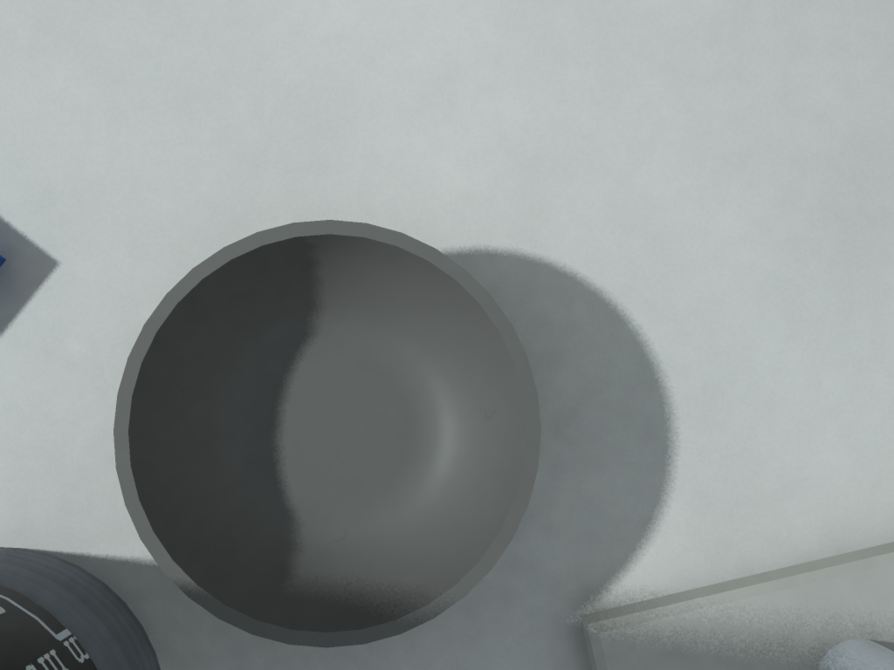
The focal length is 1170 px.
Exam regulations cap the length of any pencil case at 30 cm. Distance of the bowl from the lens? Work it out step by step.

Real span ≈ 8.7 cm
Edge pixels: (175, 584), (478, 282)
Span in pixels = √((478 - 175)² + (584 - 282)²) = 428 px
Distance from the camera = focal length × real span / span in pixels = 1170 × 8.7 / 428 = 23.8 cm
